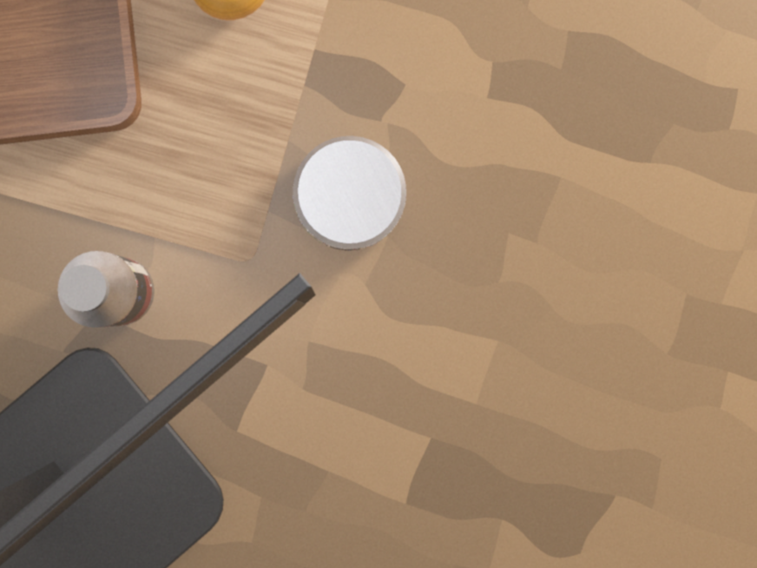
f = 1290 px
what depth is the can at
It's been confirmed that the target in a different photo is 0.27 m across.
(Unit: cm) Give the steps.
True size ≈ 8.4 cm
Opposite edges: (293, 193), (405, 193)
Apparent size = 405 - 293 = 112 px
Depth = focal length * true size / apparent size = 1290 * 8.4 / 112 = 96.8 cm
